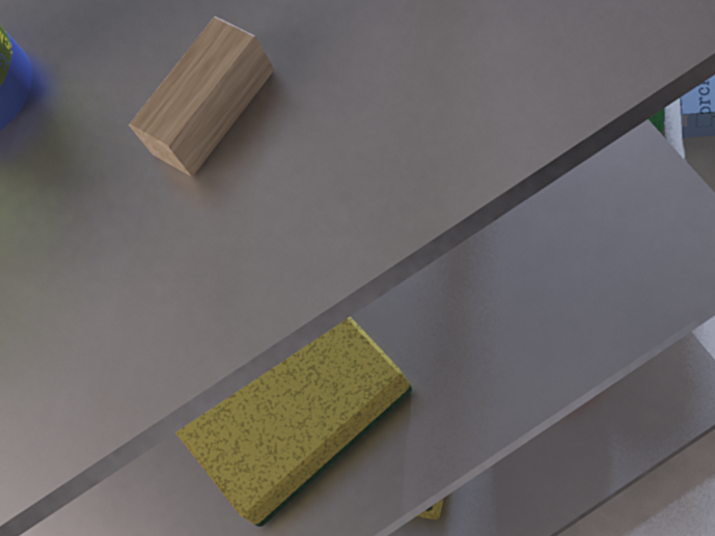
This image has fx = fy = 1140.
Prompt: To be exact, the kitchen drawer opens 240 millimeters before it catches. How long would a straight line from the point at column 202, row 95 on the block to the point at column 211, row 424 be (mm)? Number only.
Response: 249

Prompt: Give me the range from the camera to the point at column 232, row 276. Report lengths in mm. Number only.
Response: 373

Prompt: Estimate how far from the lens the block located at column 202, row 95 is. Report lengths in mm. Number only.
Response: 379

